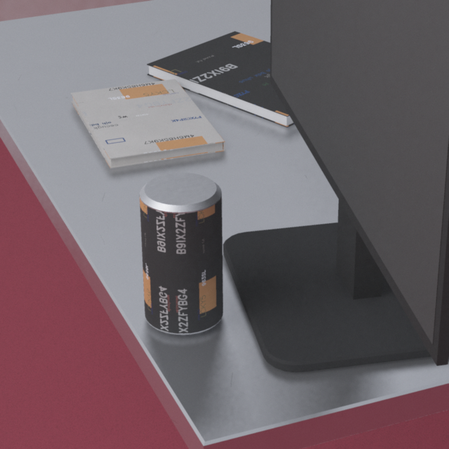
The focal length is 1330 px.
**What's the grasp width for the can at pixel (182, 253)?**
6.5 cm.

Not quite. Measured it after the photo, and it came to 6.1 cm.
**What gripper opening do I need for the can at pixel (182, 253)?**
6.1 cm.

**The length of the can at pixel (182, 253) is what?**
12.6 cm.

